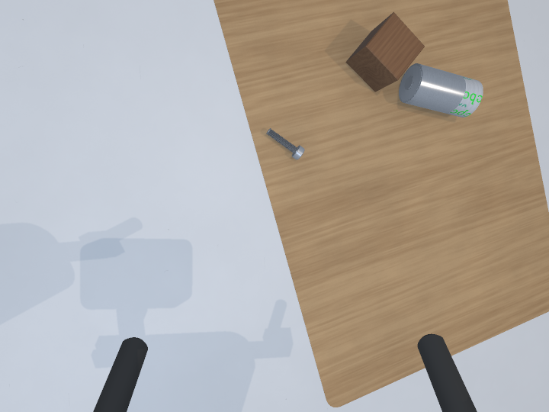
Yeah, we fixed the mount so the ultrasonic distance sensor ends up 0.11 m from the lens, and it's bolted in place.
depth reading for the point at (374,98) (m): 0.319
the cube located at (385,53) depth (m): 0.279
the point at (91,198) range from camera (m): 0.268
